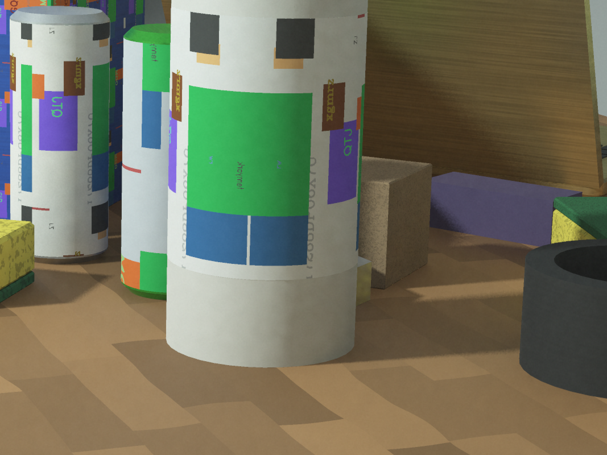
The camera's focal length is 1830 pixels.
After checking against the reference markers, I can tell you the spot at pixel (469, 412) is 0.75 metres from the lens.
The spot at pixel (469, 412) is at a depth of 0.75 metres.
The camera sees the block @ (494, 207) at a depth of 1.062 metres.
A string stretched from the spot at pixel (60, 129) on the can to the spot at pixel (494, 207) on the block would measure 0.265 metres.
